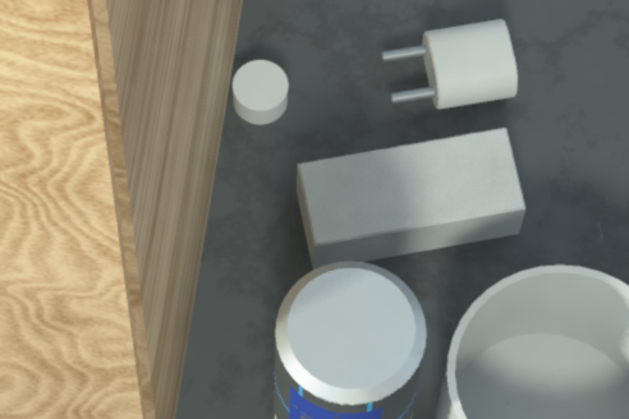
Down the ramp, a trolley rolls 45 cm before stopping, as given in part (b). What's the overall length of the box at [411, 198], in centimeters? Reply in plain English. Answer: The span of the box at [411, 198] along its longest direction is 8.7 cm.
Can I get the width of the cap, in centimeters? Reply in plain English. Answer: The span of the cap from edge to edge is 2.2 cm.
